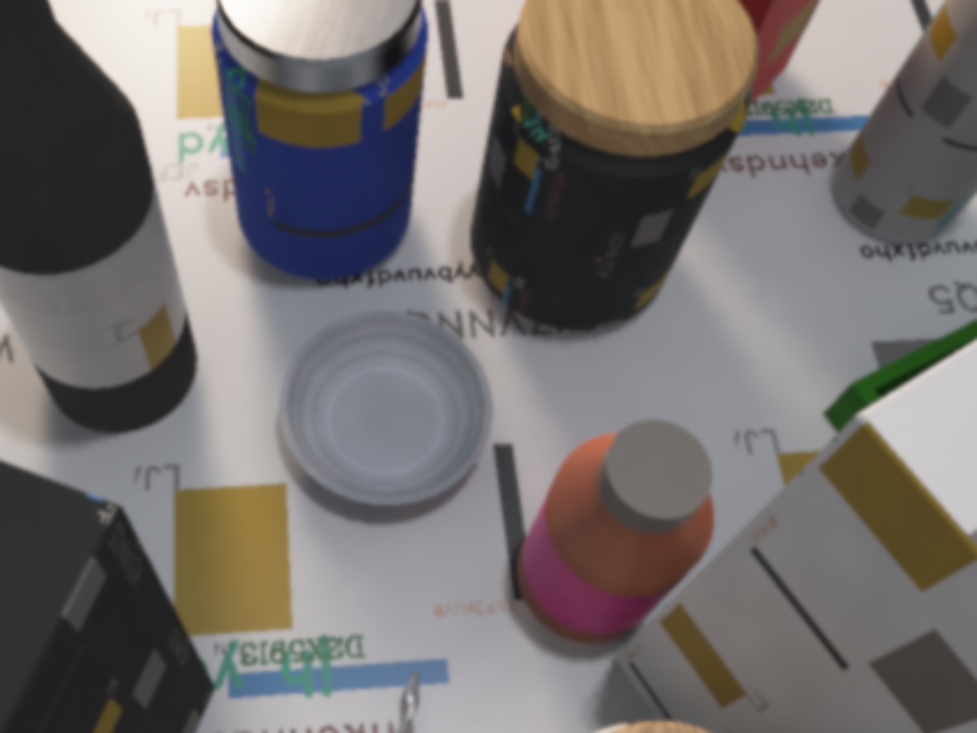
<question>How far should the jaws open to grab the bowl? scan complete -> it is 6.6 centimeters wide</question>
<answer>6.6 centimeters.</answer>
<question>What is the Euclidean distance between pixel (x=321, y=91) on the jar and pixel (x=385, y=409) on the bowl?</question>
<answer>10.8 centimeters.</answer>
